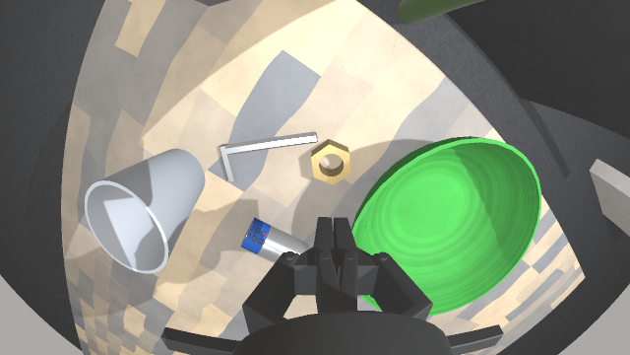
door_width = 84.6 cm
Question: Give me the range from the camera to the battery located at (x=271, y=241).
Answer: 24.4 cm

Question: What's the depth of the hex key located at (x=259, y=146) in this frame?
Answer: 22.6 cm

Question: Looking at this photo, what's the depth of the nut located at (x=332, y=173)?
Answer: 23.4 cm

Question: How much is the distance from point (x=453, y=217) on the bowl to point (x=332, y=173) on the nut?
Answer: 14.3 cm

